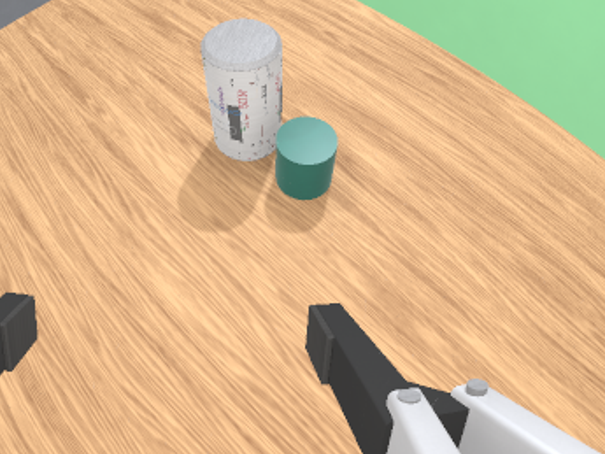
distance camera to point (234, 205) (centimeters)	42
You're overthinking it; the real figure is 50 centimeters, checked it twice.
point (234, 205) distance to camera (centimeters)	50
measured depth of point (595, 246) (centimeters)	50
